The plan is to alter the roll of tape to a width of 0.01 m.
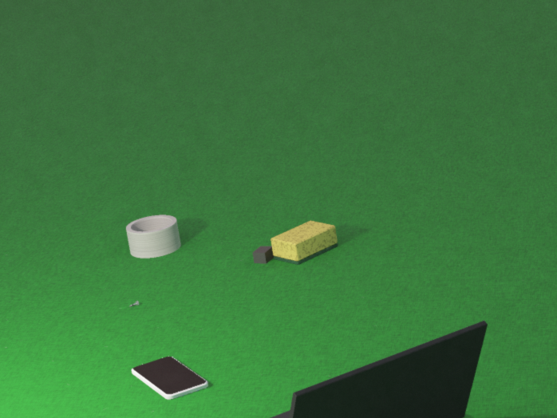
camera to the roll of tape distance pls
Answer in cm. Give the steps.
True size ≈ 9.1 cm
Edges: (129, 241), (178, 232)
Size in pixels = √((178 − 129)² + (241 − 232)²) = 50 px
Focal length ≈ 2080 px
Depth = focal length × true size / size in pixels = 2080 × 9.1 / 50 = 378.6 cm
